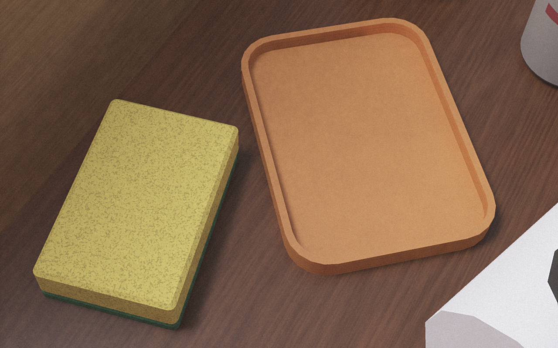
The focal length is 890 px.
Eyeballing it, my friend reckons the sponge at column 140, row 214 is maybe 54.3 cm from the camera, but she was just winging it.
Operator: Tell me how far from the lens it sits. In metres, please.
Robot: 0.402
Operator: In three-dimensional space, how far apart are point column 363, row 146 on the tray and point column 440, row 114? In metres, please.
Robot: 0.047
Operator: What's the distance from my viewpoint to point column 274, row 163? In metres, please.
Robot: 0.445
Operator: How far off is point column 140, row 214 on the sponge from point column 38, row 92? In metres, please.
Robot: 0.171
